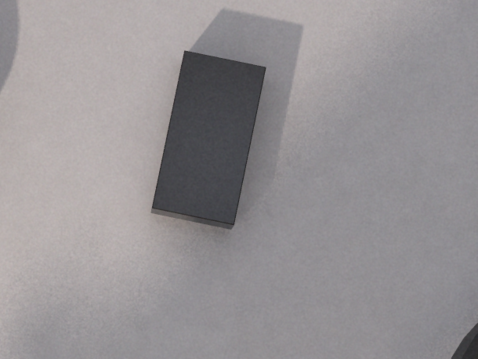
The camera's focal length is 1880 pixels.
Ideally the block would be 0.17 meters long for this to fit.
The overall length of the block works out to 0.07 meters.
